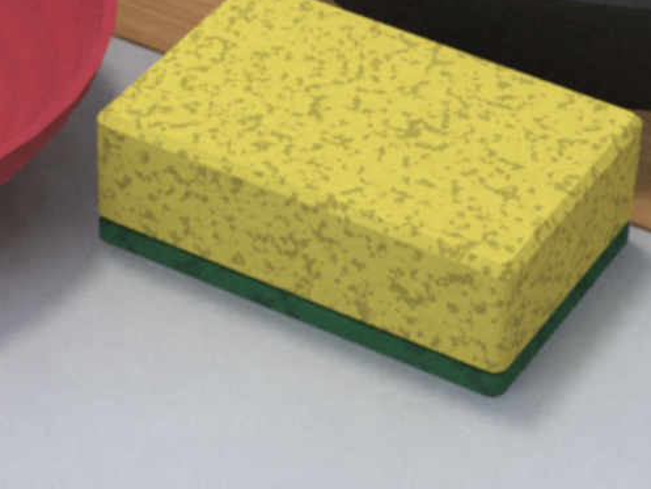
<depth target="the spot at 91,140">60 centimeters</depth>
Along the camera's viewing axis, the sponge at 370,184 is 54 centimeters out.
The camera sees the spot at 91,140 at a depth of 60 centimeters.
